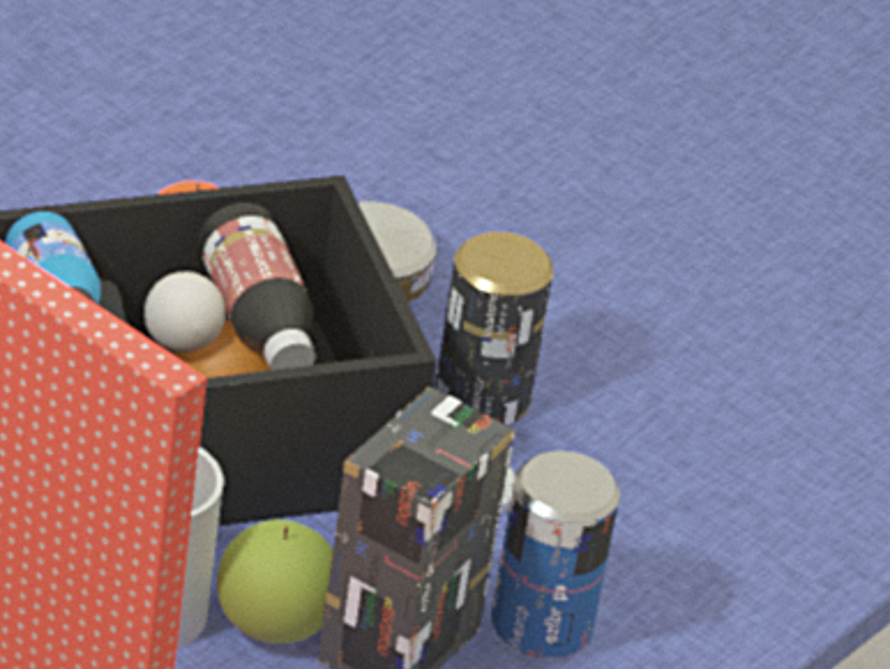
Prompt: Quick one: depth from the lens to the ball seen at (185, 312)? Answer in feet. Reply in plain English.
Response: The ball seen at (185, 312) sits about 8.7 ft away.

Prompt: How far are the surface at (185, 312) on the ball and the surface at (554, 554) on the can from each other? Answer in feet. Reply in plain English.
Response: Roughly 1 ft.

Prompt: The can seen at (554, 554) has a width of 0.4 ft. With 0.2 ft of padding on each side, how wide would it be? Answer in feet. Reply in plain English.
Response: Going by the figure you gave, it's 0.8 ft.

